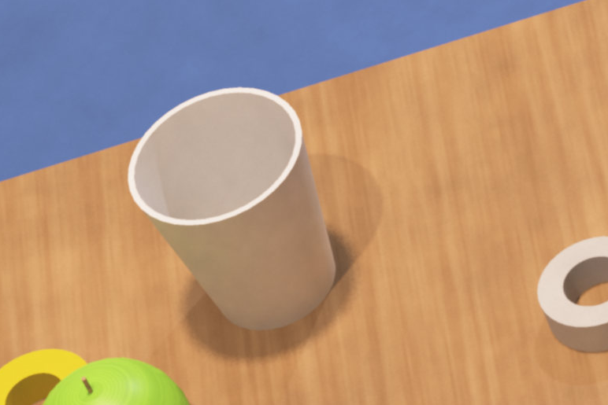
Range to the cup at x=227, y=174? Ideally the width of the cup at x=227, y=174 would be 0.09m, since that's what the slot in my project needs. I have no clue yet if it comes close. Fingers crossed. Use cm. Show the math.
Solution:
True size ≈ 8.2 cm
Edge pixels: (159, 231), (317, 191)
Size in the image = √((317 - 159)² + (231 - 191)²) = 163 px
Focal length ≈ 4210 px
Depth = focal length × true size / size in the image = 4210 × 8.2 / 163 = 211.8 cm
